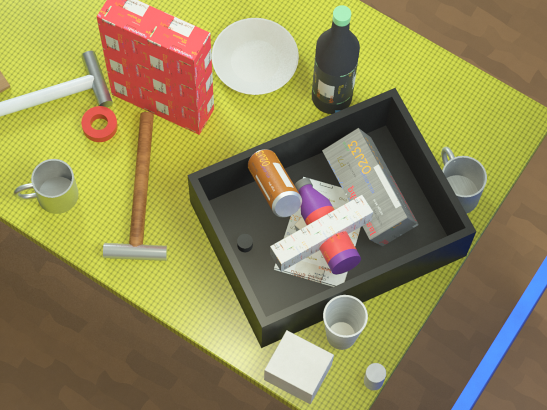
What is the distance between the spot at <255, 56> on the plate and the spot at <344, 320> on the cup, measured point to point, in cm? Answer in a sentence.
Measured point to point, the spot at <255, 56> on the plate and the spot at <344, 320> on the cup are 54 centimetres apart.
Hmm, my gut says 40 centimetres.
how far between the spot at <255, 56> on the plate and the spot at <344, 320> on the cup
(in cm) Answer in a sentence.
The 3D distance between the spot at <255, 56> on the plate and the spot at <344, 320> on the cup comes to 54 centimetres.
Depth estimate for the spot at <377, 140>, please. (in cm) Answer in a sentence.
Seen from the camera, the spot at <377, 140> lies at a depth of 255 centimetres.
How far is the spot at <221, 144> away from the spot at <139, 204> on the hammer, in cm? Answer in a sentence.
The distance from the spot at <139, 204> on the hammer to the spot at <221, 144> is 19 centimetres.
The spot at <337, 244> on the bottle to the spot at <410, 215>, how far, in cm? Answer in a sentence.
The 3D distance between the spot at <337, 244> on the bottle and the spot at <410, 215> comes to 16 centimetres.
